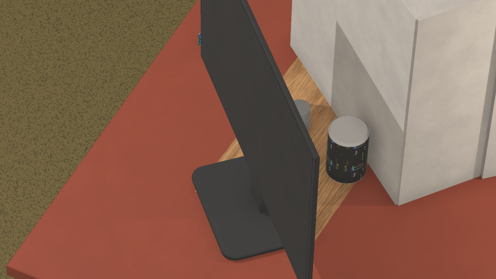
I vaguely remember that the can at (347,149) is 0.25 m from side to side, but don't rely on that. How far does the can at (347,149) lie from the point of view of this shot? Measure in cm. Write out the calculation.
Physical size ≈ 7.2 cm
Endpoints: (327, 148), (367, 151)
Apparent size = √((367 - 327)² + (151 - 148)²) = 40 px
Focal length ≈ 2020 px
Depth = focal length · physical size / apparent size = 2020 · 7.2 / 40 = 363.6 cm
